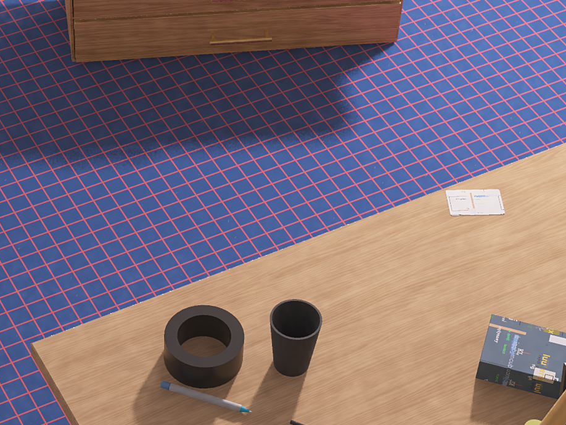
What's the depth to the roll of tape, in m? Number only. 2.33
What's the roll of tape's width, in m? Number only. 0.11
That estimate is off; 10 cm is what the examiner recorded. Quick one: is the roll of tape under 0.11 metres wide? yep
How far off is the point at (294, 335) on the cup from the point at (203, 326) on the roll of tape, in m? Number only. 0.12
